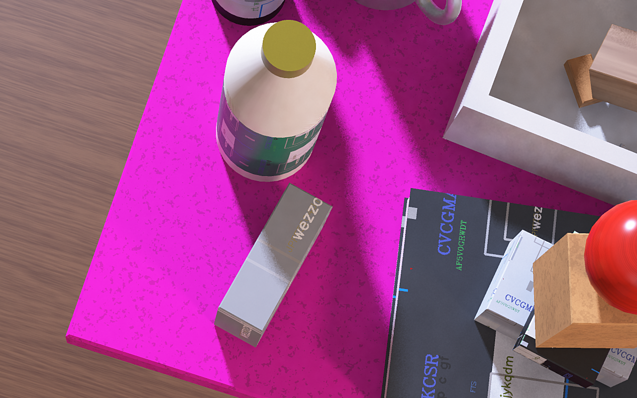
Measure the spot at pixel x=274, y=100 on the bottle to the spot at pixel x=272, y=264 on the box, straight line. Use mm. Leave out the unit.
114
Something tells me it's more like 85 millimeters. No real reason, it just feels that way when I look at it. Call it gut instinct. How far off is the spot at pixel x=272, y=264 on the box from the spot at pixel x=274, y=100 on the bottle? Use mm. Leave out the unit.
114
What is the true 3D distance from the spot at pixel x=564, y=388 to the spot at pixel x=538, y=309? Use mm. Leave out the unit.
88
